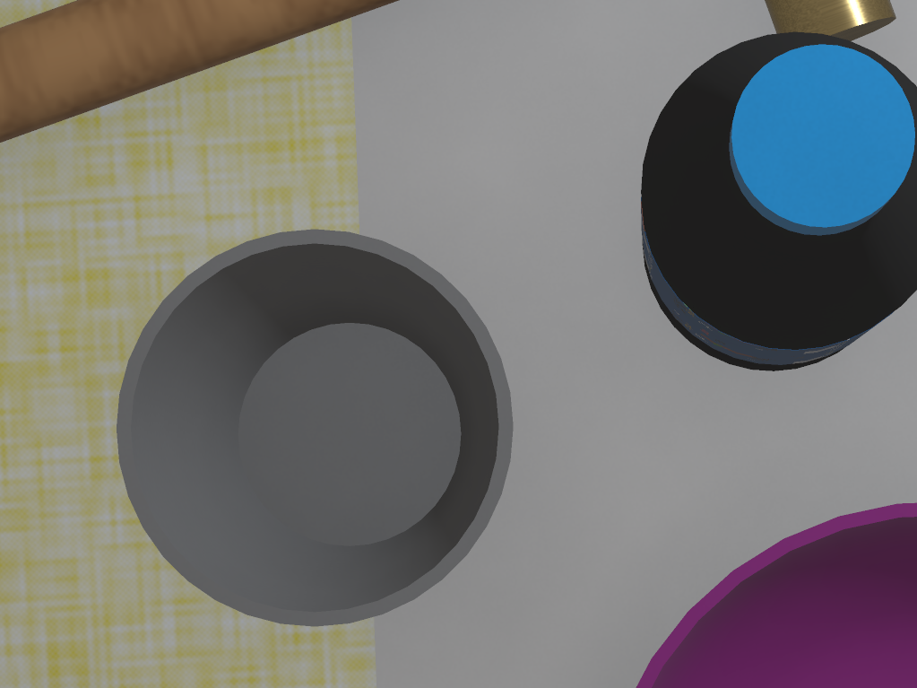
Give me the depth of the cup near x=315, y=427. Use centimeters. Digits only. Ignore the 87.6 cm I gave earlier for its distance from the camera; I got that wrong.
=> 76.9
